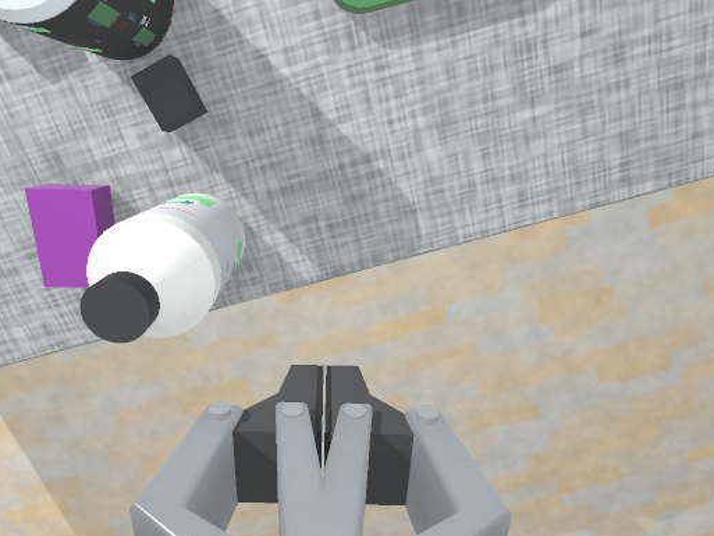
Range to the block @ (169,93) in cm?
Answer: ~27.5 centimetres
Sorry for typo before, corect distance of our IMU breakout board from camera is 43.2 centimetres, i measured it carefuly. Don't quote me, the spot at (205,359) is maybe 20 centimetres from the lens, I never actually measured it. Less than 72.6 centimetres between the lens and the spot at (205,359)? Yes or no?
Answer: no
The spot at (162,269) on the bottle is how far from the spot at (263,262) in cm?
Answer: ~12.9 centimetres
